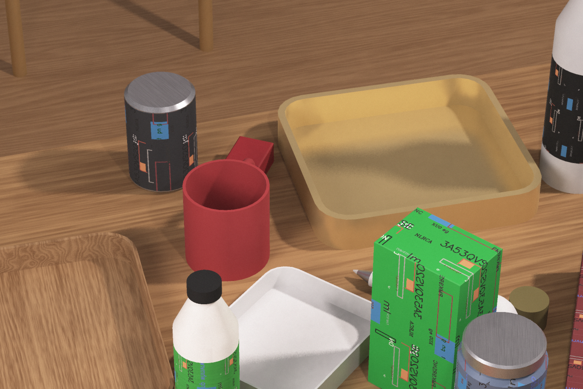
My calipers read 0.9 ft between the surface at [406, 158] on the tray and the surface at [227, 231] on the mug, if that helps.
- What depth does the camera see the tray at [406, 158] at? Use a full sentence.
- In camera coordinates, the tray at [406, 158] has a depth of 6 ft.
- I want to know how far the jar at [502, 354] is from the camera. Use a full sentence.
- The camera is separated from the jar at [502, 354] by 4.6 ft.
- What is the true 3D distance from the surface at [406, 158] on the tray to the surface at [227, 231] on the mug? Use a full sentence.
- The straight-line distance between the surface at [406, 158] on the tray and the surface at [227, 231] on the mug is 0.9 ft.
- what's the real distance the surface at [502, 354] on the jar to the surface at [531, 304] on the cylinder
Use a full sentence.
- From the surface at [502, 354] on the jar to the surface at [531, 304] on the cylinder it is 0.8 ft.
